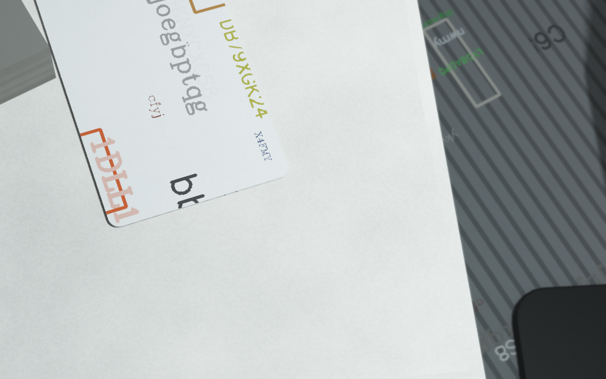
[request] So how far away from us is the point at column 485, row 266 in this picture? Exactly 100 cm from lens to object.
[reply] 100 cm
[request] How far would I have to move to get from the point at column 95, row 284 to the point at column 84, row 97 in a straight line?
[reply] 6.1 cm
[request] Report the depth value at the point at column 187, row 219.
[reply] 38.3 cm
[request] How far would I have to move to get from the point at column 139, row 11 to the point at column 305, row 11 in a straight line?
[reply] 5.3 cm
